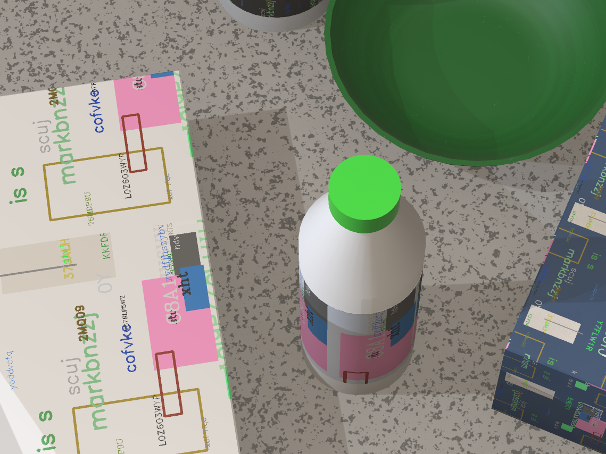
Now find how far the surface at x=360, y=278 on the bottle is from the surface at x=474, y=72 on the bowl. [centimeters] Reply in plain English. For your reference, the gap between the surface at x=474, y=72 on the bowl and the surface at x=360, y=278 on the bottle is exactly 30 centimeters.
You said it's 30 centimeters.
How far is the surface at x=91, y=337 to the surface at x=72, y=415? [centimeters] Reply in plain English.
I get 5.2 centimeters.
